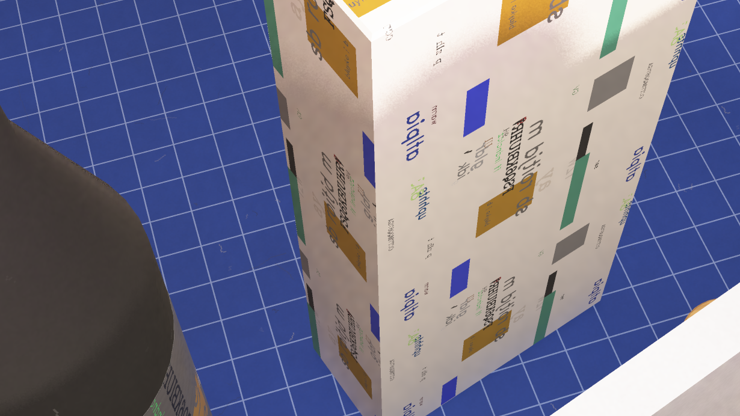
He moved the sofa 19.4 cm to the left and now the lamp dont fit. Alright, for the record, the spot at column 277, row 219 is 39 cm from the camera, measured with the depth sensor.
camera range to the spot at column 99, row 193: 21.4 cm
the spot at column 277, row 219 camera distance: 39 cm
